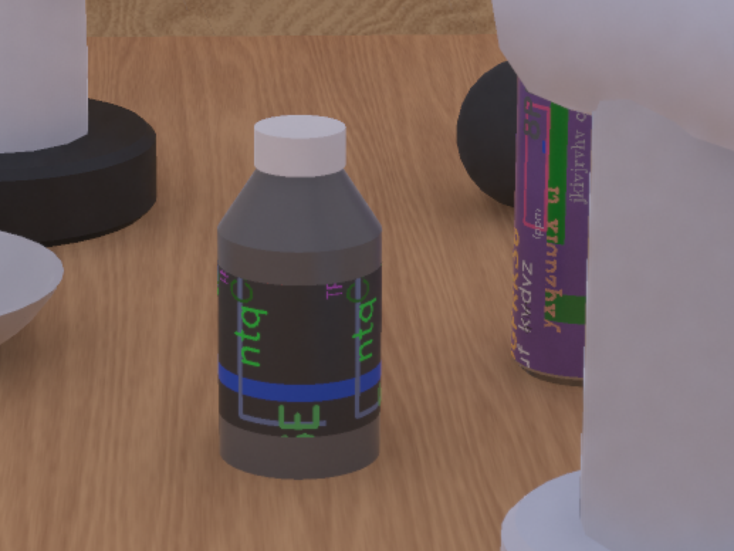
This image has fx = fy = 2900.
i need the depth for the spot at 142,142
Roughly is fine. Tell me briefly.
About 123 centimetres.
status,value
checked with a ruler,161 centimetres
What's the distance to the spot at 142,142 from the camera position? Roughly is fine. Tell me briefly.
The camera is 161 centimetres from the spot at 142,142.
